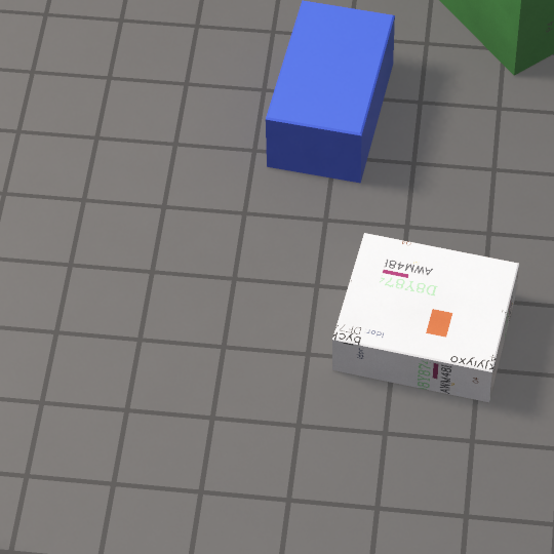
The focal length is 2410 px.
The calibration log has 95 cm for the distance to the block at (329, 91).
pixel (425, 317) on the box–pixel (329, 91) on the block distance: 10.8 cm
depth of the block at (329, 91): 95 cm
